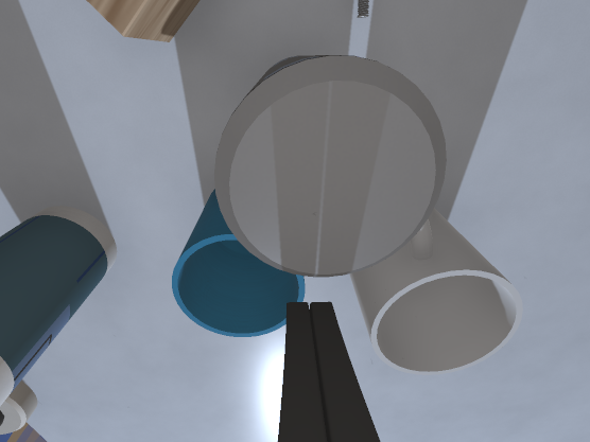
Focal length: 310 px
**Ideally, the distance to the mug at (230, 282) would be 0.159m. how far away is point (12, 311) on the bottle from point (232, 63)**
approximately 0.169m

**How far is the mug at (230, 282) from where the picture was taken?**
approximately 0.197m

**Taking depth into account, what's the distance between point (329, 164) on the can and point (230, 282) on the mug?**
approximately 0.149m

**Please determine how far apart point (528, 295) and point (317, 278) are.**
approximately 0.179m

